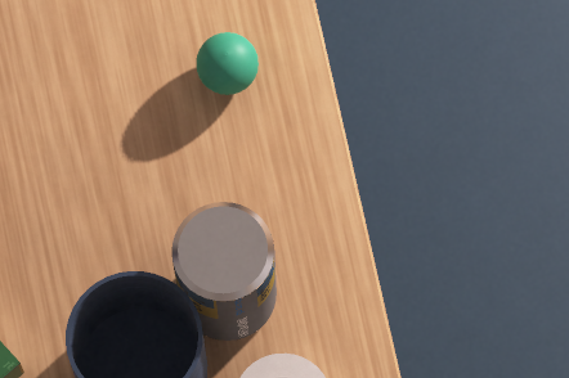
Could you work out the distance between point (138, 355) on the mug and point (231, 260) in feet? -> 0.5
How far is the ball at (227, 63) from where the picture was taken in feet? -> 7.2
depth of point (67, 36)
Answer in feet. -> 7.4
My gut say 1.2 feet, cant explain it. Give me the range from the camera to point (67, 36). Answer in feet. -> 7.4
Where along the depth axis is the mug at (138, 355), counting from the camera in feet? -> 7.1
